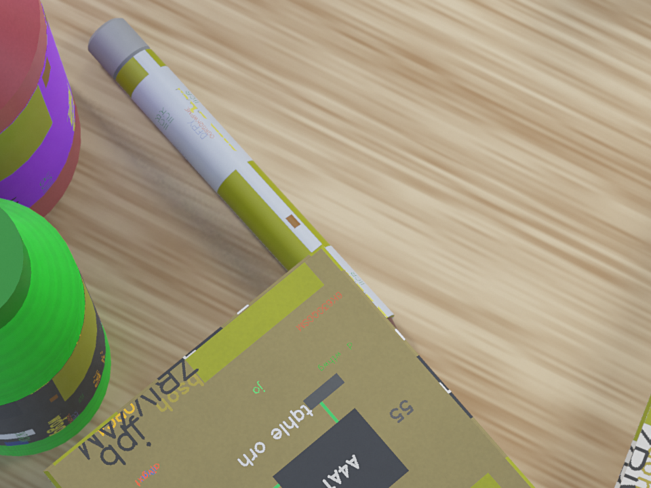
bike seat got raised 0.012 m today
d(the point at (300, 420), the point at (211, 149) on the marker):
0.15 m
